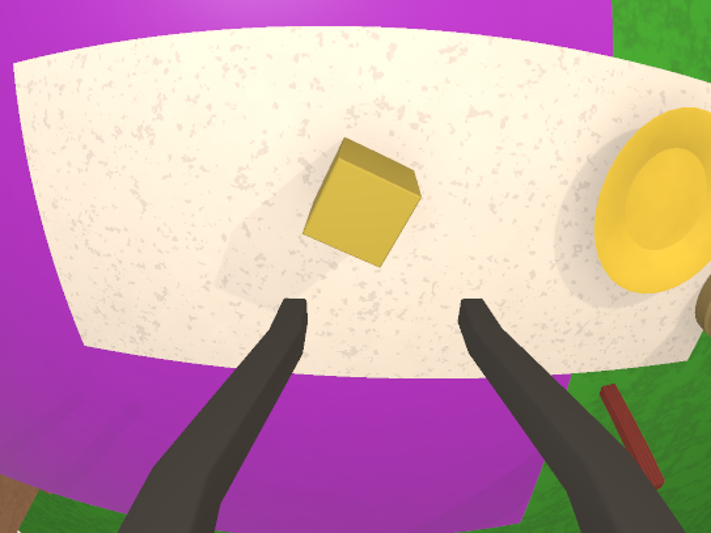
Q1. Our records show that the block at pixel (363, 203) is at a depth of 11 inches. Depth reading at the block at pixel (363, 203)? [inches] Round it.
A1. 11 inches.

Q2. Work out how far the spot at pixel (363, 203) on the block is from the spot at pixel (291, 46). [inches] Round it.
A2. About 5 inches.

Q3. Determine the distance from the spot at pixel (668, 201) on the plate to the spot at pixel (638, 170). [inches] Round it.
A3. About 2 inches.

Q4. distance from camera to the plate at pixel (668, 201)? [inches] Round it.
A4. About 13 inches.

